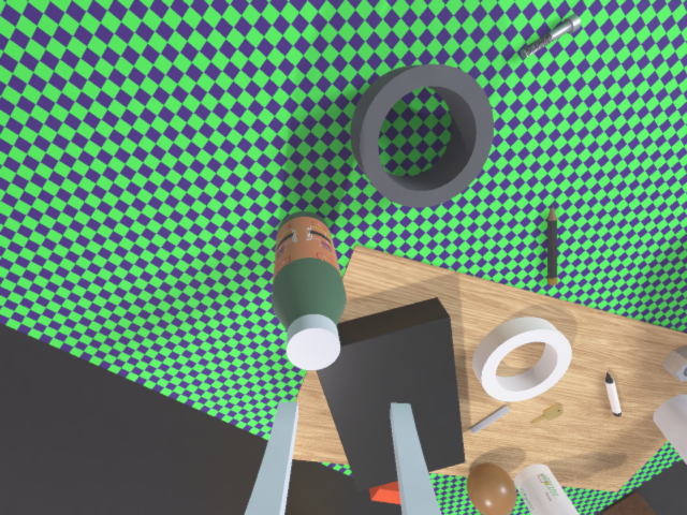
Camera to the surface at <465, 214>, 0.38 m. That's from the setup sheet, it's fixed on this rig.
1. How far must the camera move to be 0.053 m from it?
0.327 m
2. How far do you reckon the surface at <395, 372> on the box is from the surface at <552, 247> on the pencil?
~0.22 m
